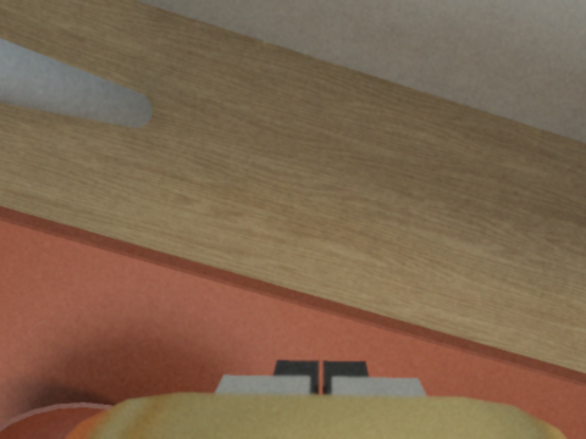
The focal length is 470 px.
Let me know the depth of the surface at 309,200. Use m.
1.24 meters or so.
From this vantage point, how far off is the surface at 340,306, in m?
The depth is 0.35 meters.
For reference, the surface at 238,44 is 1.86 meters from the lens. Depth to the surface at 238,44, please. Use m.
It's 1.86 meters.
